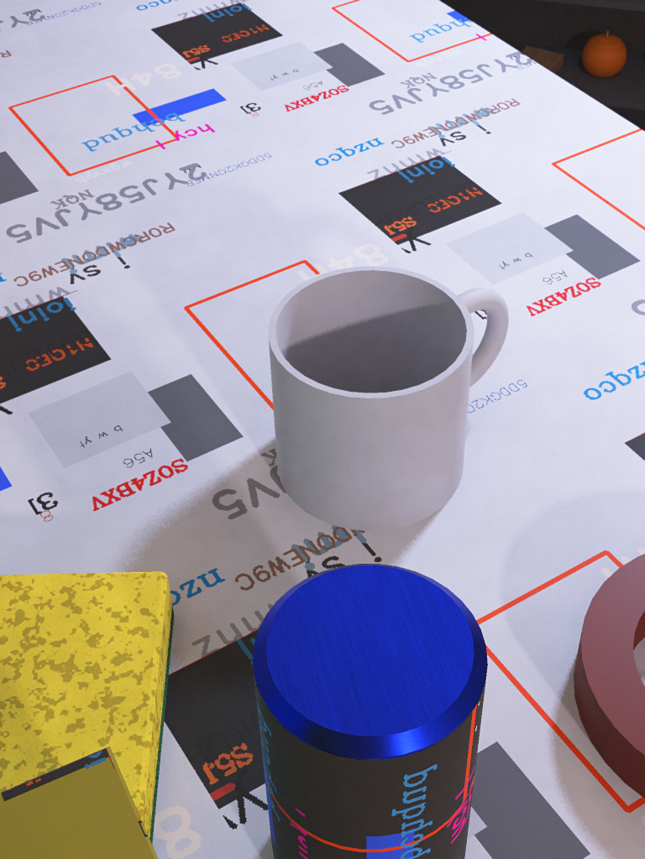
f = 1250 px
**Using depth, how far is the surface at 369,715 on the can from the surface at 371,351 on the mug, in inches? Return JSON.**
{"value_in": 10.6}

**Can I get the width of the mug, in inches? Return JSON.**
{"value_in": 3.3}

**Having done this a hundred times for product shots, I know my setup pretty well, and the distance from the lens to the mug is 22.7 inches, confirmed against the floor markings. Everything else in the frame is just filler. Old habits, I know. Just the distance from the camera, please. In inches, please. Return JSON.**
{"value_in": 22.7}

